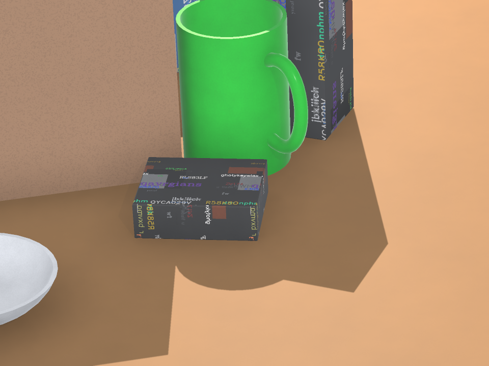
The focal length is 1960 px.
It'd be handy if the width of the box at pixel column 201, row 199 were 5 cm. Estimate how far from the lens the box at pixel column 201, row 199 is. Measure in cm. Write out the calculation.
True span ≈ 9.4 cm
Edges: (135, 197), (266, 200)
Span in pixels = √((266 - 135)² + (200 - 197)²) = 131 px
Depth = focal length · true span / span in pixels = 1960 · 9.4 / 131 = 140.6 cm
